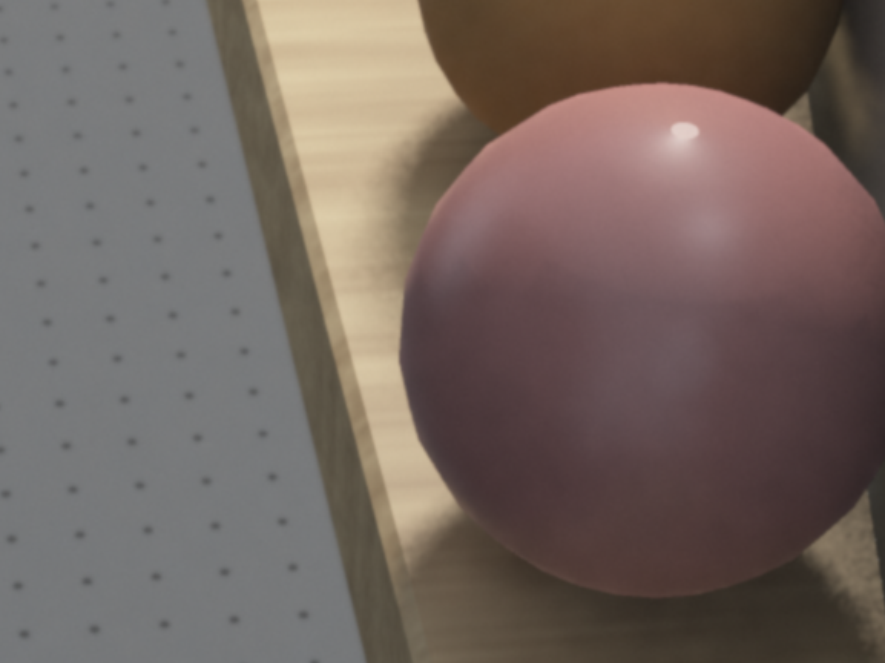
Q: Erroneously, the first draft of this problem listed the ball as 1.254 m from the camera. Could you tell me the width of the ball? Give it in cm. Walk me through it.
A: Distance ≈ 43.3 cm
Edges: (475, 158), (837, 520)
Apparent size = √((837 − 475)² + (520 − 158)²) = 512 px
Focal length ≈ 3410 px
True size = distance × apparent size / focal length = 43.3 × 512 / 3410 = 6.5 cm
